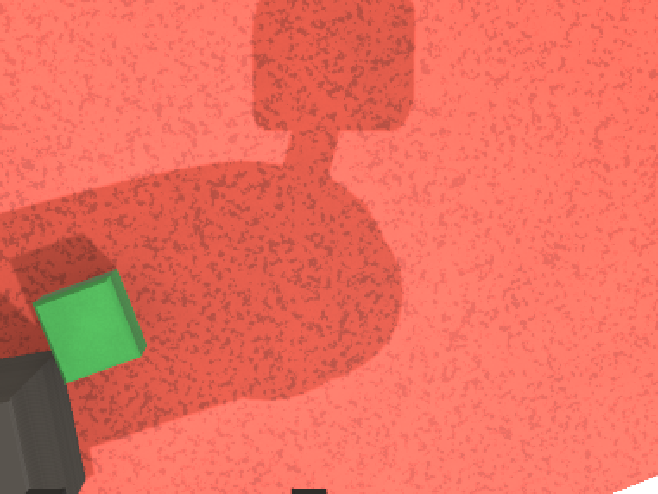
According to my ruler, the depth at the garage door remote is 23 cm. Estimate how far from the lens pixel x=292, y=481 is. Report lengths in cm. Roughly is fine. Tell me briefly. Roughly 25 cm from the viewpoint.
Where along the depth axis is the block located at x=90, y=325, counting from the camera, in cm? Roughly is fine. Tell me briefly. It's 22 cm away.
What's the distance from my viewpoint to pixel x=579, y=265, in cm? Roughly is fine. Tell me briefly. Somewhere near 26 cm.
